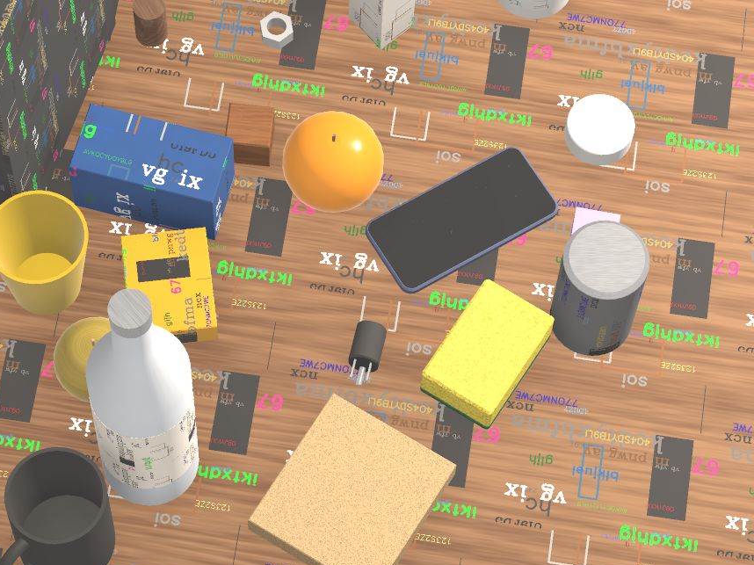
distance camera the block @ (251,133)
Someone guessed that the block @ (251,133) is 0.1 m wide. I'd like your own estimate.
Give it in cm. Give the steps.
Actual size ≈ 3.8 cm
Edges: (226, 132), (272, 137)
Apparent size = √((272 - 226)² + (137 - 132)²) = 46 px
Focal length ≈ 2670 px
Depth = focal length · actual size / apparent size = 2670 · 3.8 / 46 = 220.6 cm
